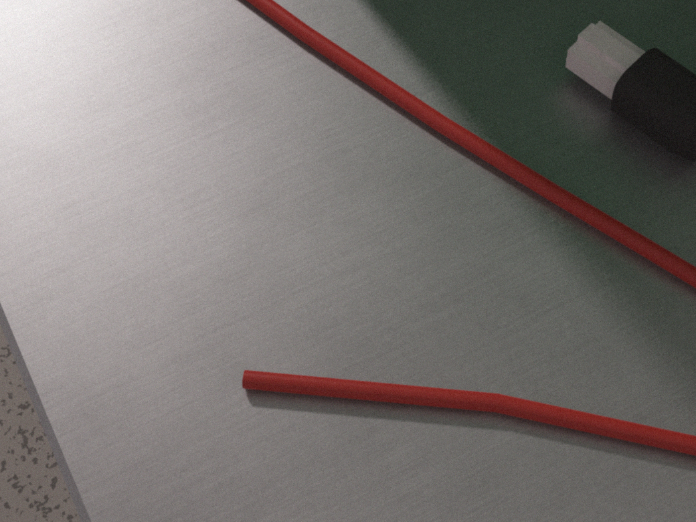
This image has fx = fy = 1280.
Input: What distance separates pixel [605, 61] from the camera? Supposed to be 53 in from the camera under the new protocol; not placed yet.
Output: 11.6 in
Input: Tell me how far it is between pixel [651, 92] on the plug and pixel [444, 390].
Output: 3.3 in
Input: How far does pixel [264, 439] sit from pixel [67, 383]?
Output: 1.7 in
